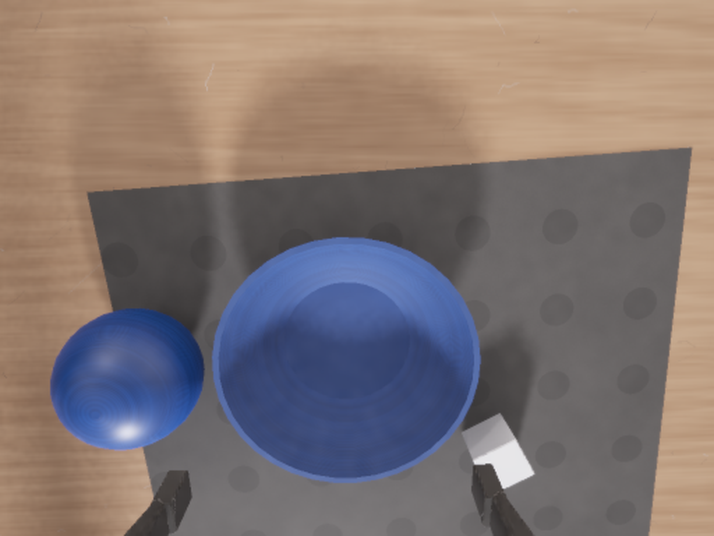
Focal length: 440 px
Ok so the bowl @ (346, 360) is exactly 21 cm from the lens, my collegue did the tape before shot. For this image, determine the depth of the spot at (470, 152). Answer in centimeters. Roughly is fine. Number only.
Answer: 19
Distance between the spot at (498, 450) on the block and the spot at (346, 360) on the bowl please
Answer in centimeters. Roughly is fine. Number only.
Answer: 8
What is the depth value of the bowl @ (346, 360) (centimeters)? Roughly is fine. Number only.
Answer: 21
